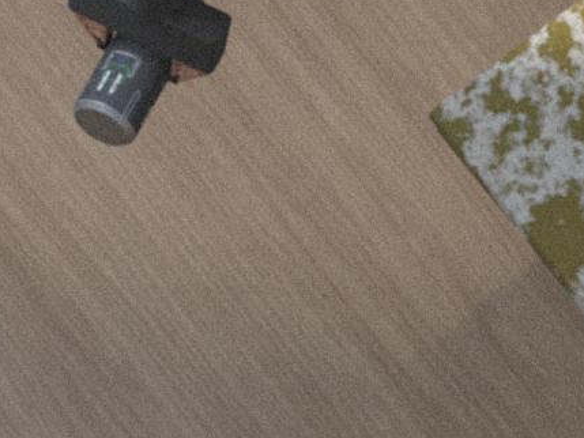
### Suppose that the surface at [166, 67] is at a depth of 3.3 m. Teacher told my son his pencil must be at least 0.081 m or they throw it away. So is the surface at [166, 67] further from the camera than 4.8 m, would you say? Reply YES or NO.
NO

